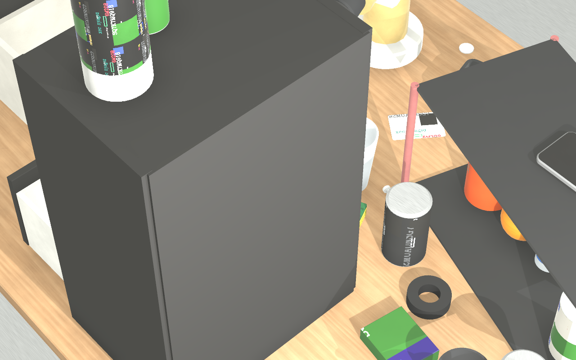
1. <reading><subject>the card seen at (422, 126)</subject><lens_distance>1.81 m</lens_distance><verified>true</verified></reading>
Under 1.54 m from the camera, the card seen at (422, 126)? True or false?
false
